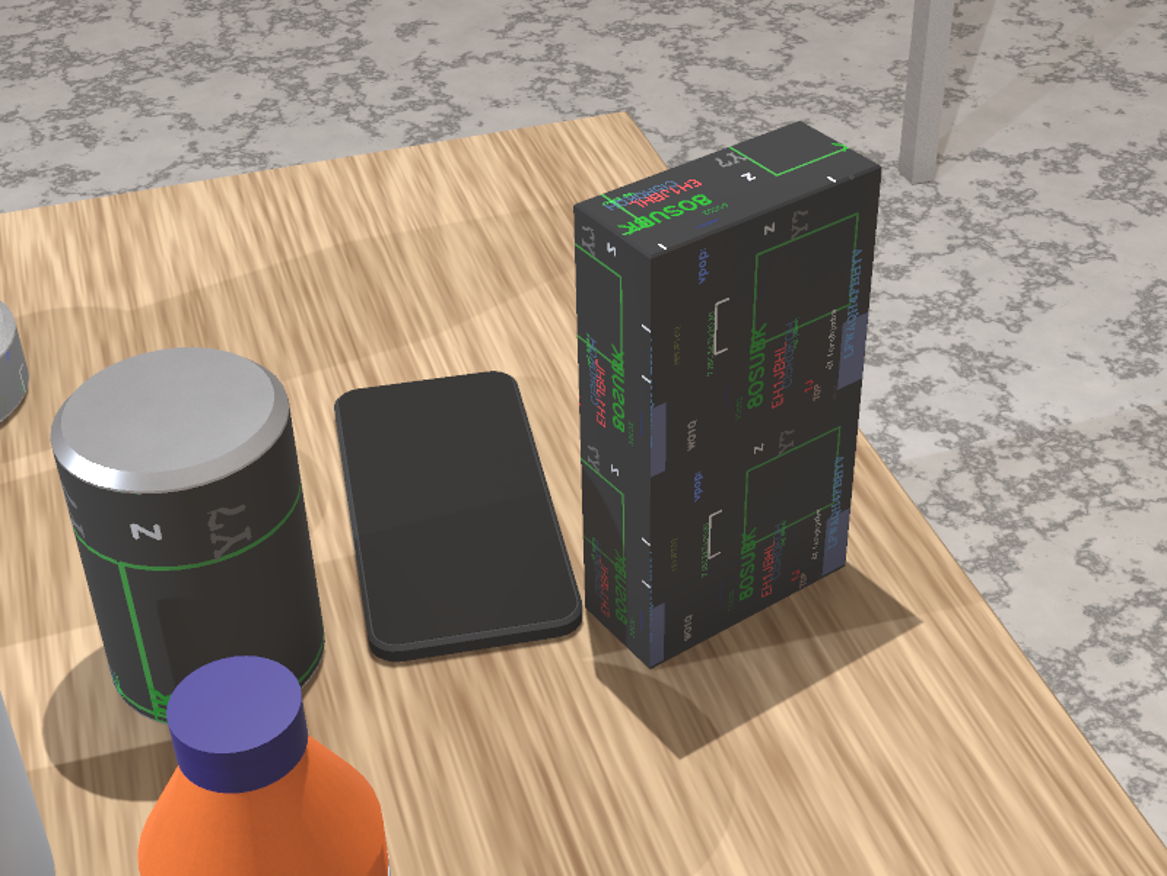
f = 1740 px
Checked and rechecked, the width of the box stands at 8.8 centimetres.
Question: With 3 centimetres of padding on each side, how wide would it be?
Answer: 14.8 centimetres

